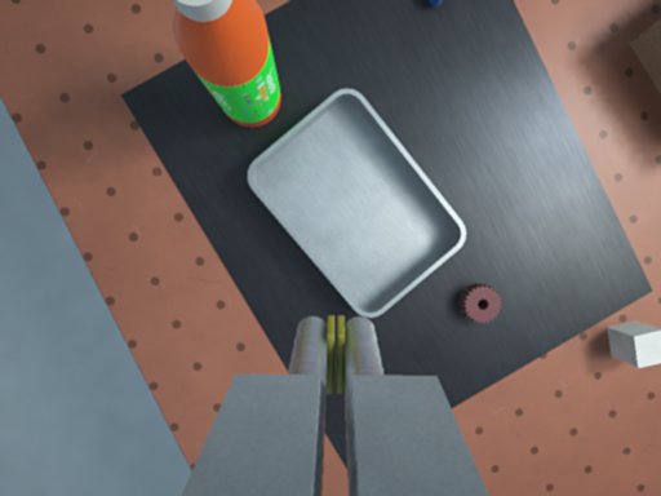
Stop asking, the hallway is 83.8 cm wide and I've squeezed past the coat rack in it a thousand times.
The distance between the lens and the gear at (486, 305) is 34 cm.
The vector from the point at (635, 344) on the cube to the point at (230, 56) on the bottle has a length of 40.7 cm.
